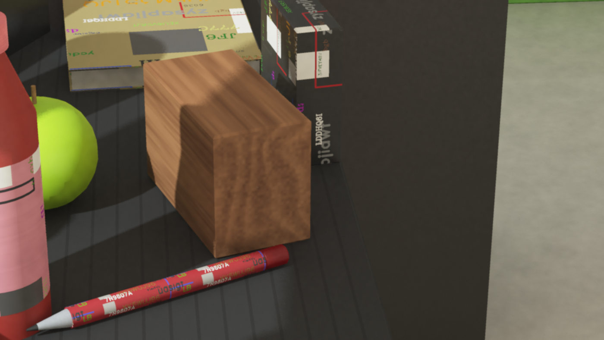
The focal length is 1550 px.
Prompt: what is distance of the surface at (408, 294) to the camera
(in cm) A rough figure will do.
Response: 235

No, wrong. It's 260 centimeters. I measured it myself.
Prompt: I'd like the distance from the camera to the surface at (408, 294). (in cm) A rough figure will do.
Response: 260

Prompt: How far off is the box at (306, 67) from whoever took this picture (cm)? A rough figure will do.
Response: 96

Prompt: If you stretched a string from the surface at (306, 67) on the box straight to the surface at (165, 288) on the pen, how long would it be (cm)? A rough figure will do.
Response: 19

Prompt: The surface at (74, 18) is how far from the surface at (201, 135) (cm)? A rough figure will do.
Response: 35

